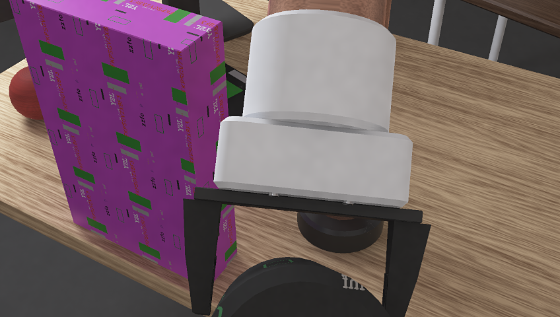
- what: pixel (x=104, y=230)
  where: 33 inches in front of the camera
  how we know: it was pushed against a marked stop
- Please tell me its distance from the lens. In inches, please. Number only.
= 33
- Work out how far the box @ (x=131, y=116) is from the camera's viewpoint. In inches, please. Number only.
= 26.3
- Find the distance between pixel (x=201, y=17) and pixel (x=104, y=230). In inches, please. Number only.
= 13.6
